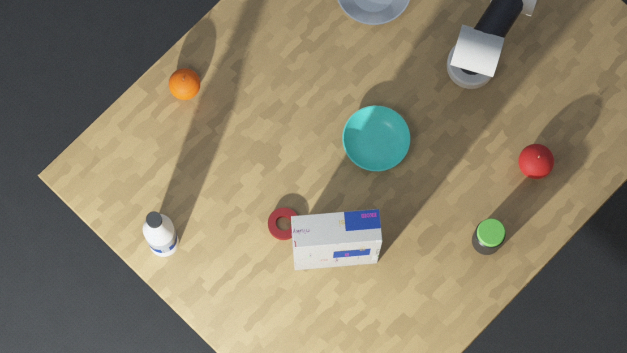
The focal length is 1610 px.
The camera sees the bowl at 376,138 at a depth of 334 centimeters.
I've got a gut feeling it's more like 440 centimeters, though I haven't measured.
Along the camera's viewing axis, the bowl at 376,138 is 334 centimeters out.
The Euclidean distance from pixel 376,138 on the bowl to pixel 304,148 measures 15 centimeters.
